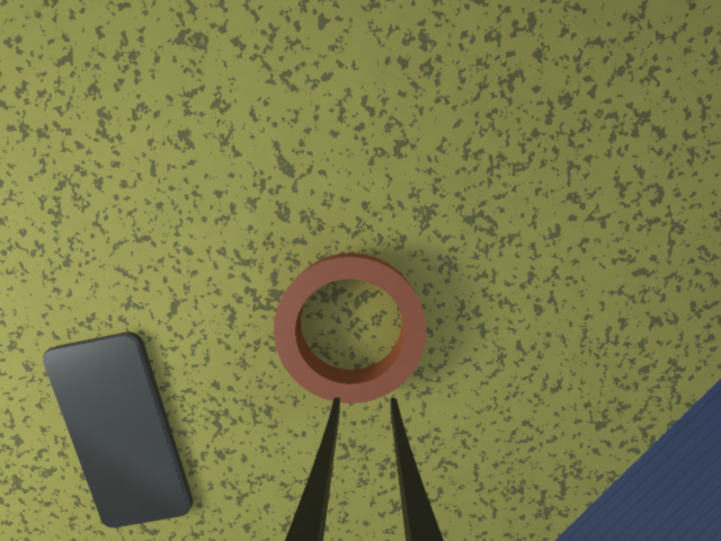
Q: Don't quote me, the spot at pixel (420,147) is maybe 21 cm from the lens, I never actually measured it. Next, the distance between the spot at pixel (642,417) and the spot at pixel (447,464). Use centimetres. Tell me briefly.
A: About 15.7cm, straight-line.
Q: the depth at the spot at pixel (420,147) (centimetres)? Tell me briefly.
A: 26cm, roughly.
